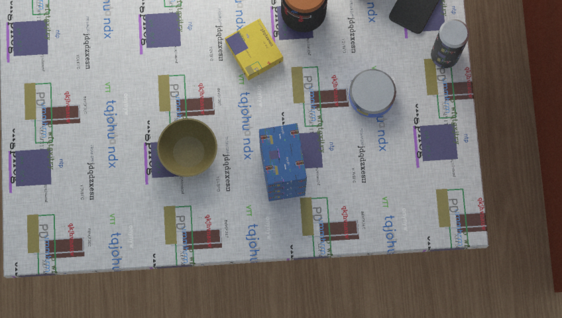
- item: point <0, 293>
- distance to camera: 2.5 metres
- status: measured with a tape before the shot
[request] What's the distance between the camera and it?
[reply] 2.5 metres
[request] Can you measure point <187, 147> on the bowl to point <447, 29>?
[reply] 0.42 metres
